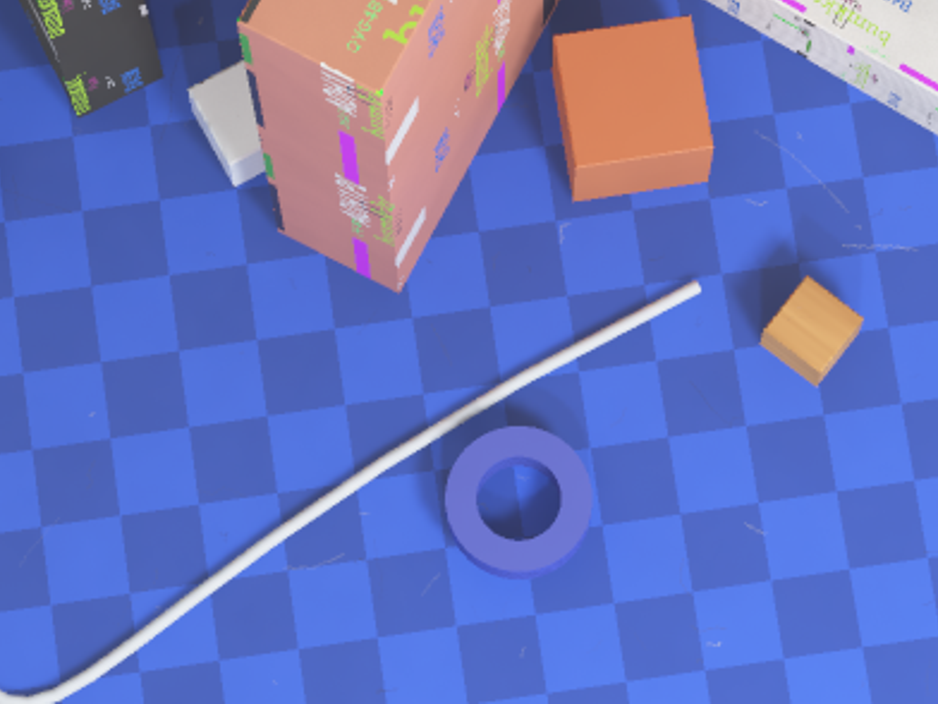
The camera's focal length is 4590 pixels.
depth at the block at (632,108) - 1.7m
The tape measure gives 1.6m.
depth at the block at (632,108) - 1.6m
